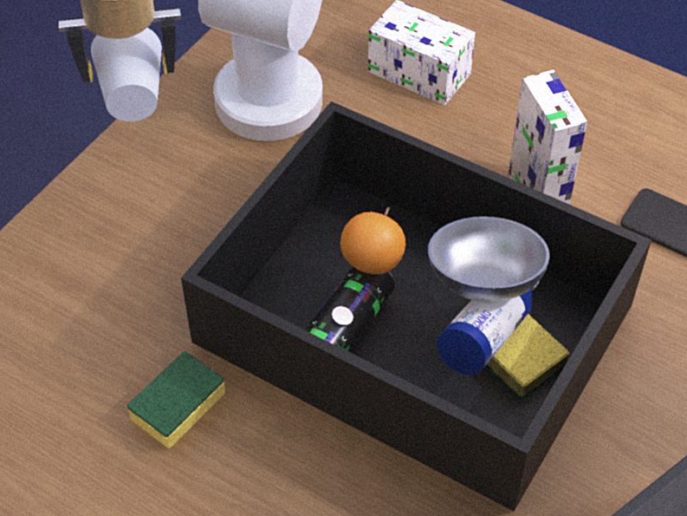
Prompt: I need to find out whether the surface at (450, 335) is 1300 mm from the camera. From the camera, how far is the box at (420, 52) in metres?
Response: 1.61 m

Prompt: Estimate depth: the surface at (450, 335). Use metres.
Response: 1.31 m

